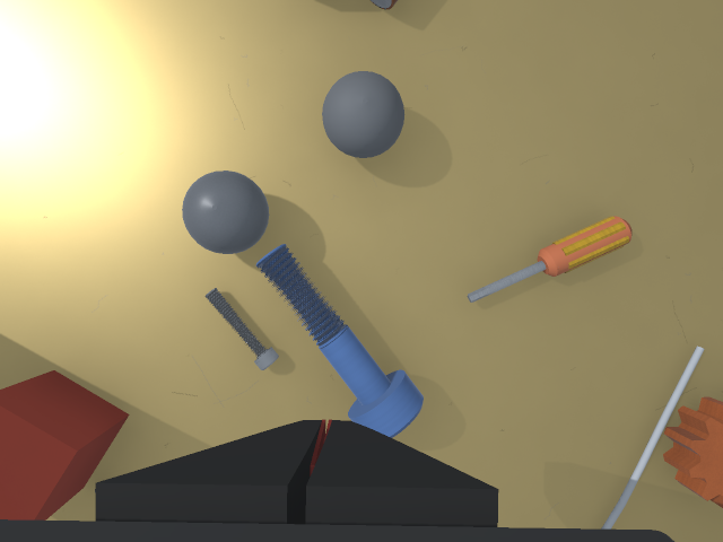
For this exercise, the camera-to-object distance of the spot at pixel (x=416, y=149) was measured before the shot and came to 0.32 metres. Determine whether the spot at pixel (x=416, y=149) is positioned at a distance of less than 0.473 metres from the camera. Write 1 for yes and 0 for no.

1

